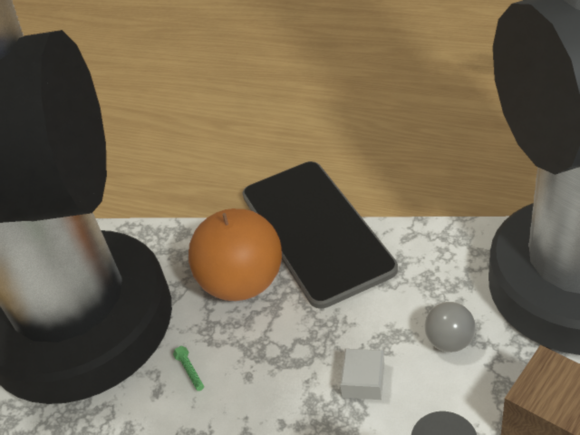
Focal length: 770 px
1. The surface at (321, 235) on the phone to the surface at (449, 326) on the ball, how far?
Roughly 14.6 centimeters in a straight line.
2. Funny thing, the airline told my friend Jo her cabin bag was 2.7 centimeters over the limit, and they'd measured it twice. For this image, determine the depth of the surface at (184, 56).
That's 85.5 centimeters.
